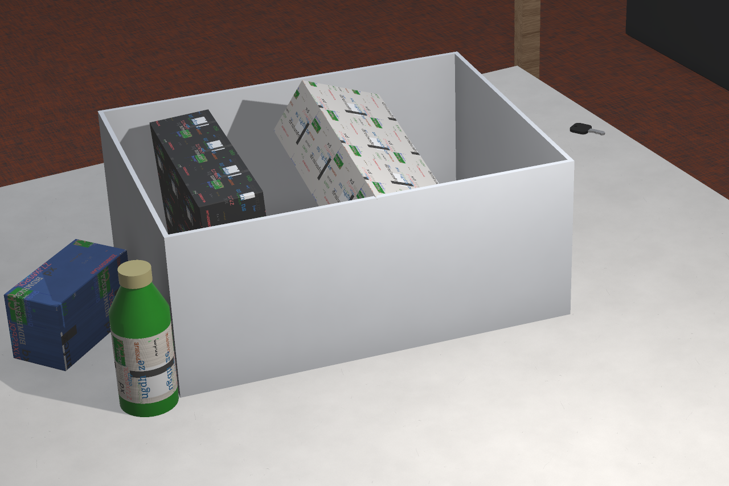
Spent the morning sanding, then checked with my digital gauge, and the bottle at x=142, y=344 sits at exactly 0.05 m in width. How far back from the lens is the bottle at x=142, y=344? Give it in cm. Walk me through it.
Actual size ~ 5.0 cm (given)
Edges: (112, 341), (172, 334)
Size in the image = sqrt((172 - 112)**2 + (341 - 334)**2) = 60 px
Focal length ~ 1720 px
Distance = focal length * actual size / size in the image = 1720 * 5.0 / 60 = 143.3 cm
